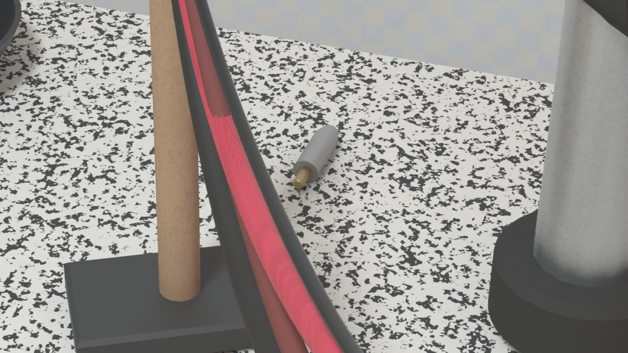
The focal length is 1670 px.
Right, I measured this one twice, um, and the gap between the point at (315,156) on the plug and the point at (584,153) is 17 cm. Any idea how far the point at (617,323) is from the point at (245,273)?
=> Straight line: 21.1 cm.
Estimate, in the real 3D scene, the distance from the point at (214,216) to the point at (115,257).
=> I get 18.7 cm.
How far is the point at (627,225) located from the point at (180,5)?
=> Straight line: 19.8 cm.
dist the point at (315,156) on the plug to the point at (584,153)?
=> It comes to 17 cm.
